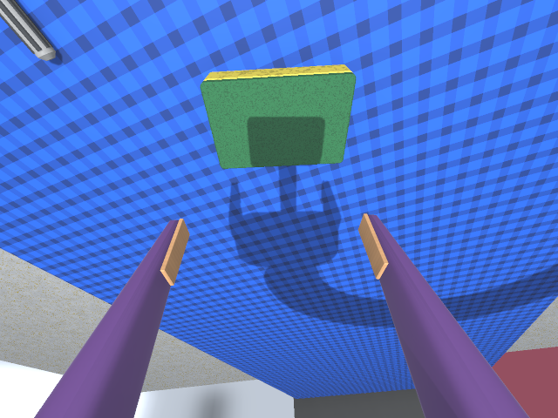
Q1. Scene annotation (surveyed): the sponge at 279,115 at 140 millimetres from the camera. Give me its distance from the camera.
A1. 140 millimetres

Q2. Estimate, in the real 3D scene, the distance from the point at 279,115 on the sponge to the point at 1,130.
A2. 203 millimetres

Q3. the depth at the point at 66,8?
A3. 124 millimetres

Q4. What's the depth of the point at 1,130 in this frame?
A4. 169 millimetres

